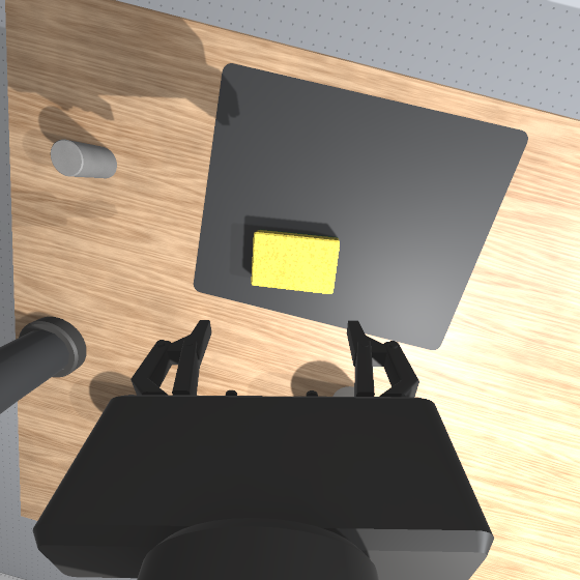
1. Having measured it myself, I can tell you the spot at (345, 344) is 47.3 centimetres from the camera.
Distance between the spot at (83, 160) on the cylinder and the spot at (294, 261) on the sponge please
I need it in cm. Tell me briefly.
I get 27.2 centimetres.
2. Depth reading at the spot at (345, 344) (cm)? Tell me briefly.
It's 47.3 centimetres, as stated.
